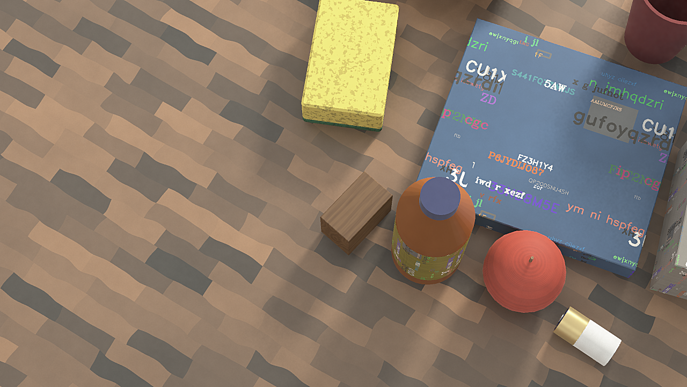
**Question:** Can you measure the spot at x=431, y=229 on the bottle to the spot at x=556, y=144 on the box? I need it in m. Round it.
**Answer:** About 0.18 m

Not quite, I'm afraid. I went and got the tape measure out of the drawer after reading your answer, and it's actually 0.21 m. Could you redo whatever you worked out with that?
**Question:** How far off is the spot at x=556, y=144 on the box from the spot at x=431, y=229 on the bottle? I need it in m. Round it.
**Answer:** 0.21 m

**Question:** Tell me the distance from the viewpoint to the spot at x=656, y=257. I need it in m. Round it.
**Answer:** About 1.06 m

